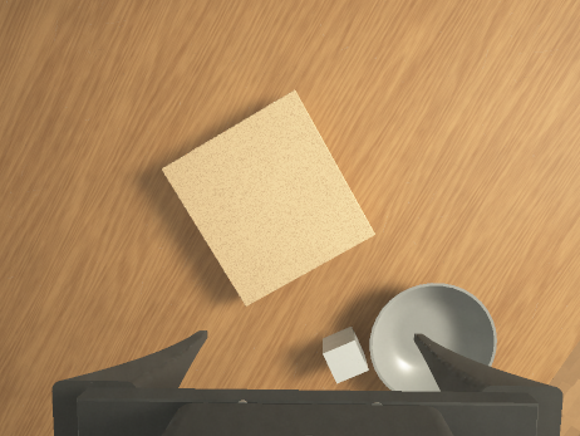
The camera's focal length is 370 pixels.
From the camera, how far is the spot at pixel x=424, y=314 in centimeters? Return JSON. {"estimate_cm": 40.8}
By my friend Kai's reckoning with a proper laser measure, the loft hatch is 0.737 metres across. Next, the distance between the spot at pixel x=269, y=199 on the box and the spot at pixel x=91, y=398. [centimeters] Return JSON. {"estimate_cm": 29.1}
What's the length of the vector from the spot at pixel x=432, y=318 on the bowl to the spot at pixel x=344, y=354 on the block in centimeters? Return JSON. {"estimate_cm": 11.1}
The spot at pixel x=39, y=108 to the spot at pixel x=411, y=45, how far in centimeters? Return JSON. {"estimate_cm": 40.3}
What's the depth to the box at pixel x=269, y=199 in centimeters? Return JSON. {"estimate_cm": 37.9}
